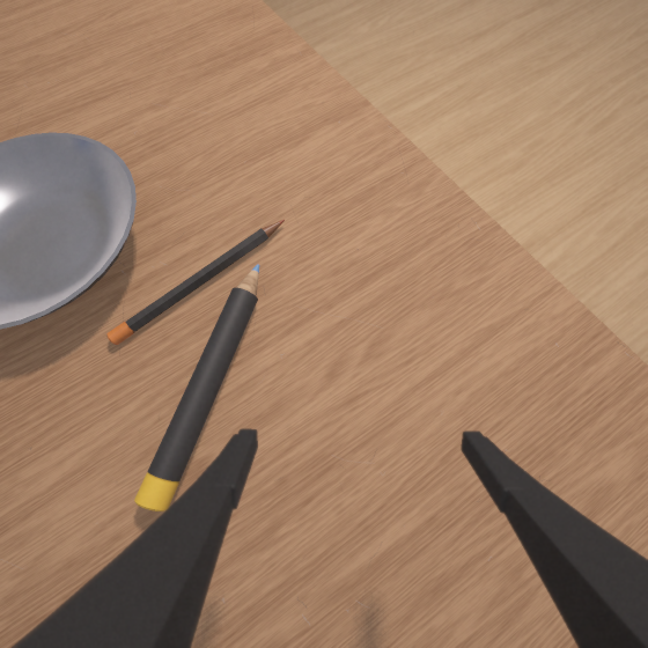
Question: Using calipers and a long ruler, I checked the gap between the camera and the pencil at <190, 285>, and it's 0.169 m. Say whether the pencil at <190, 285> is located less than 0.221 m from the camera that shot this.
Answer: yes

